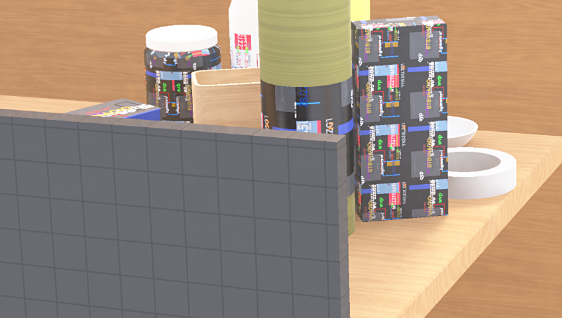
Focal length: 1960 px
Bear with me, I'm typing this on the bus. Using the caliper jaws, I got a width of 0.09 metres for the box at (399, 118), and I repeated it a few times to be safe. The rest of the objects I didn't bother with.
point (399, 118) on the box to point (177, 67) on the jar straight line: 0.41 metres
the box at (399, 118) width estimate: 0.09 metres
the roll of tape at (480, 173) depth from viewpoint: 1.97 metres
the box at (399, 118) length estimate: 0.2 metres
